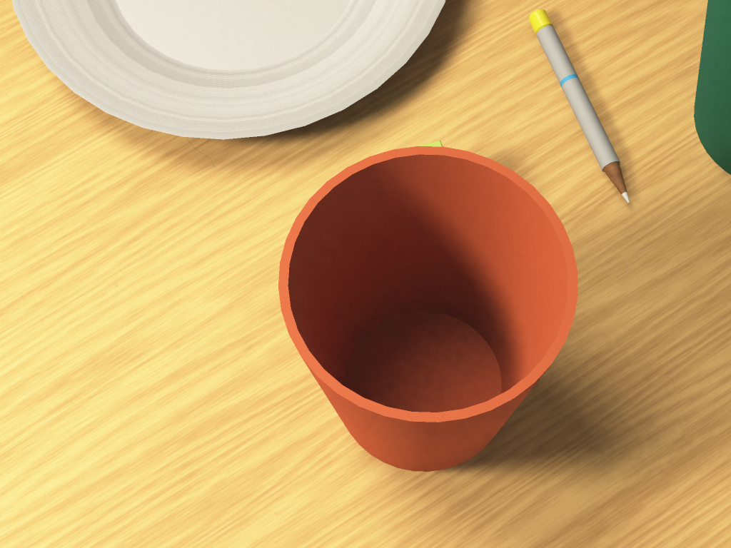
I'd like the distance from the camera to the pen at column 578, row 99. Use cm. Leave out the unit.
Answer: 58
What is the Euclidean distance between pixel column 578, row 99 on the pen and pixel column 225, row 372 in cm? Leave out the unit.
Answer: 17.6
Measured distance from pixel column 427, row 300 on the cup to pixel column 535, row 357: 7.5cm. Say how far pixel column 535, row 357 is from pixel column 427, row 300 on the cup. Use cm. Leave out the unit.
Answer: 7.5
